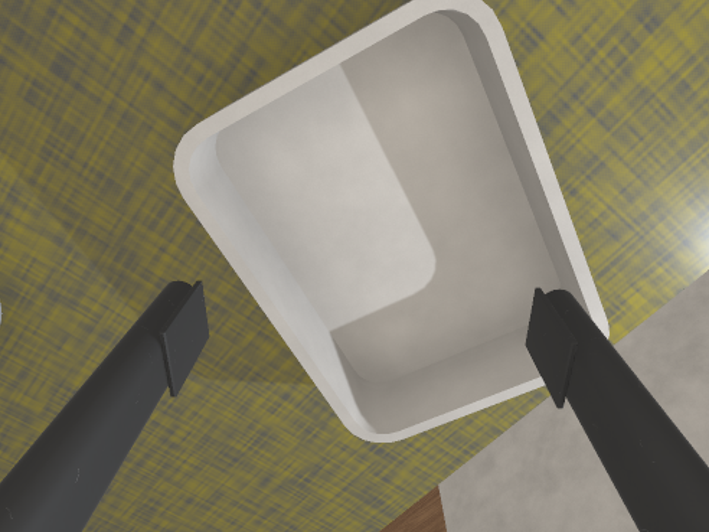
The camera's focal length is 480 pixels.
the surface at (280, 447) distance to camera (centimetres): 38.8
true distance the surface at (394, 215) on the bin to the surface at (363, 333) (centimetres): 9
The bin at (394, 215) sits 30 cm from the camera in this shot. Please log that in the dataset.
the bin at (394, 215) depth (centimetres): 30
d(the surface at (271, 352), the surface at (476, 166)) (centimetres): 19.4
